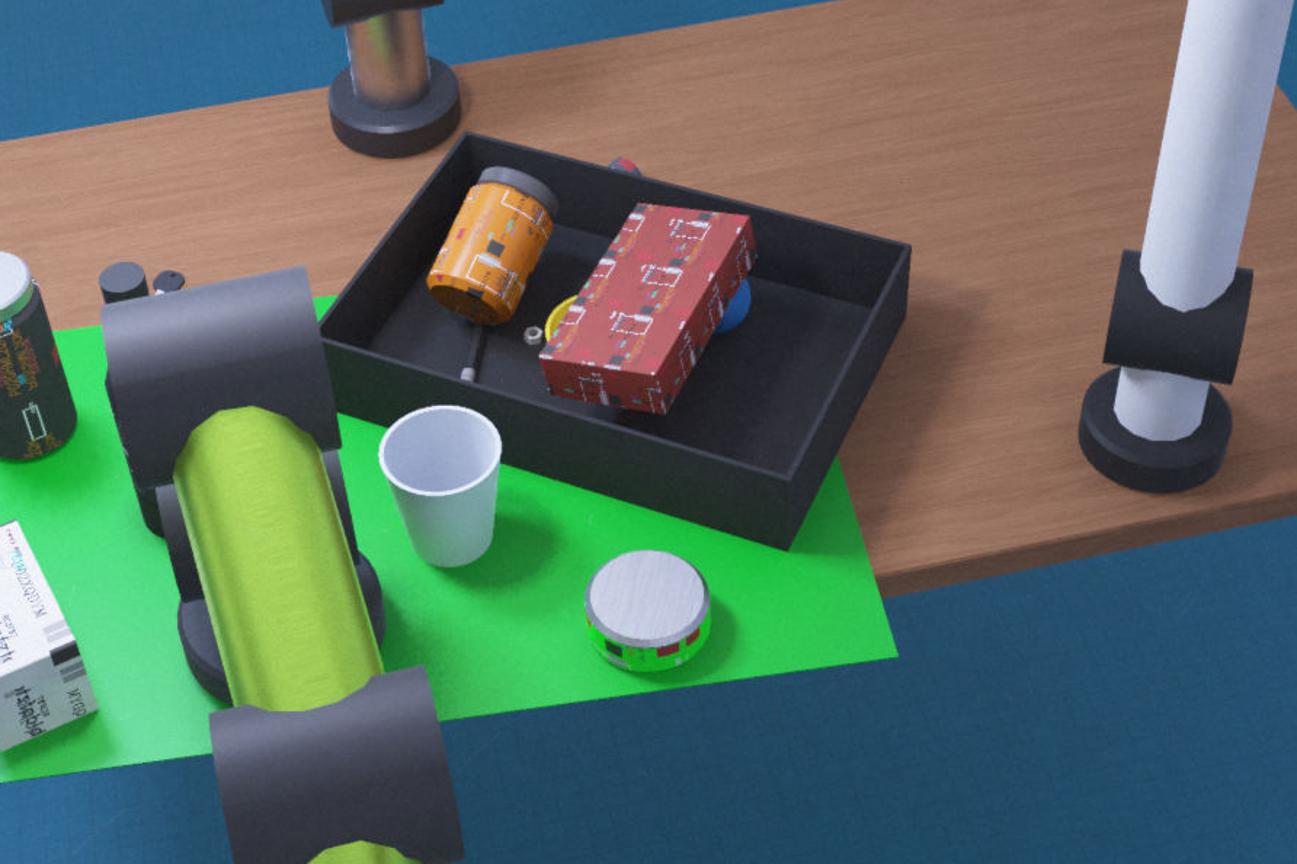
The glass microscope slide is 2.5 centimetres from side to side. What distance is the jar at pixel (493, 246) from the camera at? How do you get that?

Real span ≈ 6.9 cm
Opposite edges: (453, 226), (534, 264)
Apparent span = √((534 − 453)² + (264 − 226)²) = 89 px
Focal length ≈ 2160 px
Depth = focal length × real span / apparent span = 2160 × 6.9 / 89 = 167.5 cm
